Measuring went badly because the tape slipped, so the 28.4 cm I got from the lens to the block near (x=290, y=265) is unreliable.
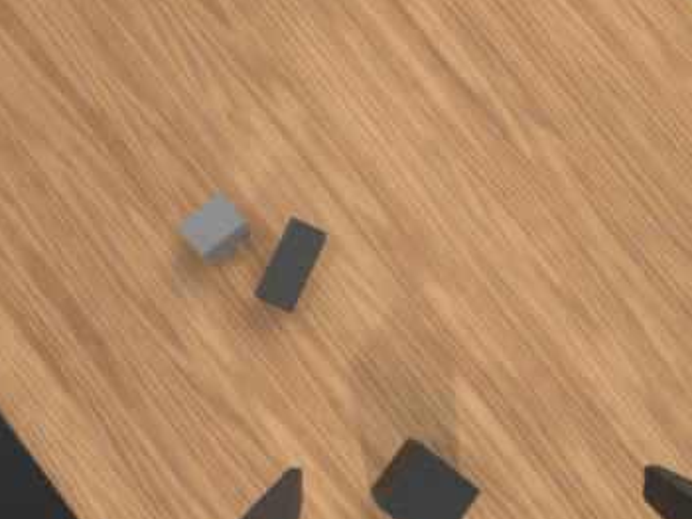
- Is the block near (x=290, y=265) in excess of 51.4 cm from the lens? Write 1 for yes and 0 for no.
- 0
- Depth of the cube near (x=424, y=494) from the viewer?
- Approx. 31.8 cm.
